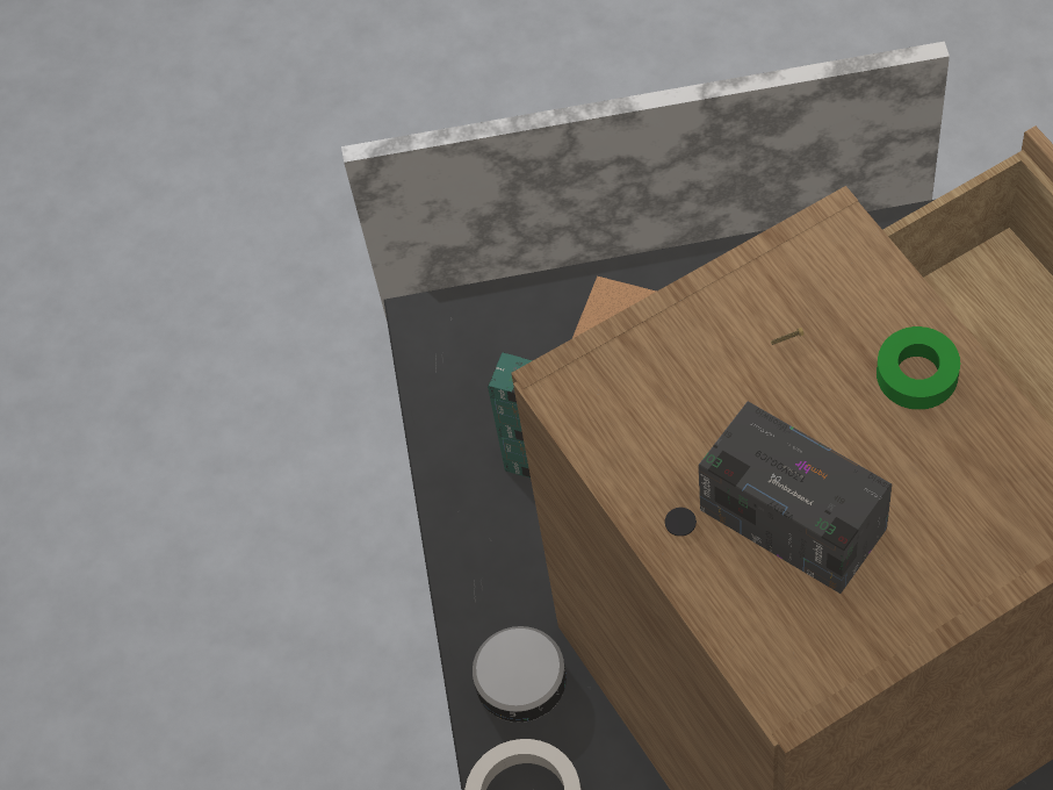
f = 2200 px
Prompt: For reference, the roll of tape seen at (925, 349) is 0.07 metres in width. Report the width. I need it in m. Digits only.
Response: 0.07

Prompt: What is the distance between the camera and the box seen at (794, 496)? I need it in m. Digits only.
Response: 1.74

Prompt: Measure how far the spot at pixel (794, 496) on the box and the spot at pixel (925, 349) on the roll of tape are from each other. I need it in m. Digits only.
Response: 0.22

